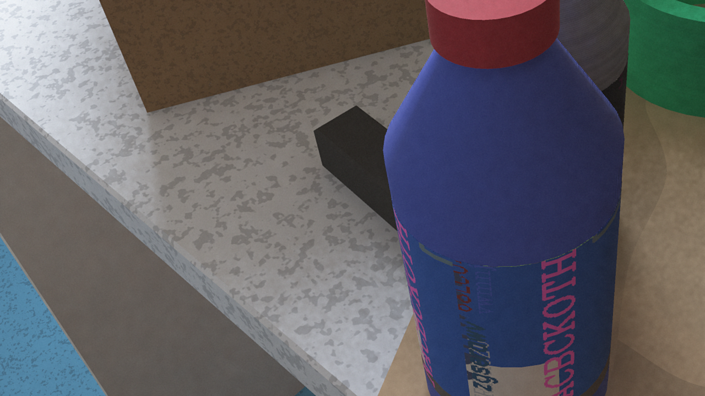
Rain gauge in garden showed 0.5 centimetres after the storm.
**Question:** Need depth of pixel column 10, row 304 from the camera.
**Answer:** Approx. 152.6 centimetres

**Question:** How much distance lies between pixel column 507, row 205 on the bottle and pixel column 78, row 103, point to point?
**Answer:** Approx. 31.3 centimetres

